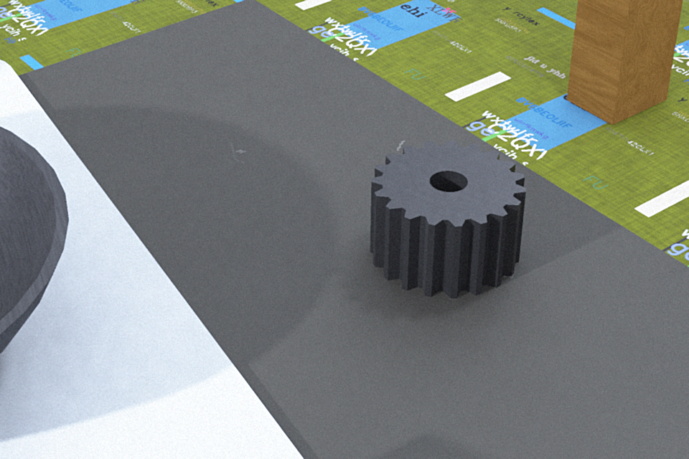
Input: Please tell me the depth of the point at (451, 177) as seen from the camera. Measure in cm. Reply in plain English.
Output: The distance between the lens and the point at (451, 177) is 37.6 centimetres.
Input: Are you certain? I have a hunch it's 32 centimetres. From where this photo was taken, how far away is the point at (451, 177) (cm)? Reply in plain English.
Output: The point at (451, 177) sits 37.6 centimetres from the camera.
